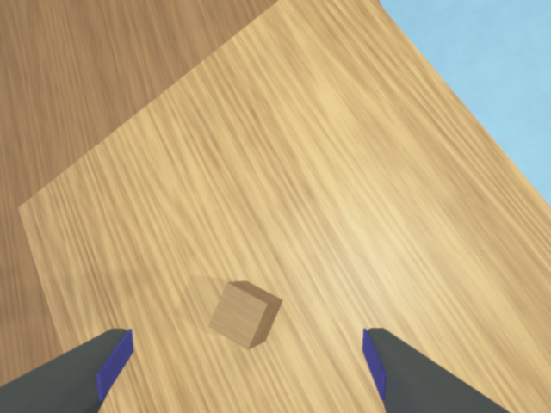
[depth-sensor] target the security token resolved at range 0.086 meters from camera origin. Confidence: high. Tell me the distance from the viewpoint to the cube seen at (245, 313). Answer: Roughly 0.253 meters
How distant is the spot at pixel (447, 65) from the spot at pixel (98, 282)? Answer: Roughly 1.018 meters
